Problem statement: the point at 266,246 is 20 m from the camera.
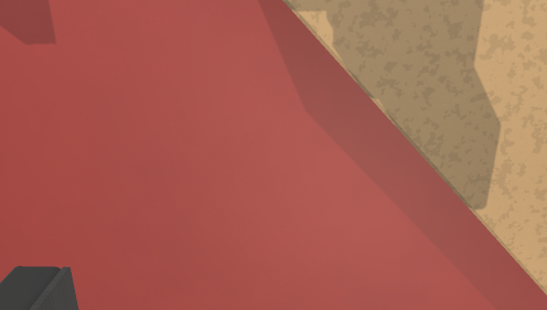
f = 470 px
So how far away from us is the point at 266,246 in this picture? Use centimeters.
That 20 m doesn't fit this picture. I'd estimate 20.3 cm.
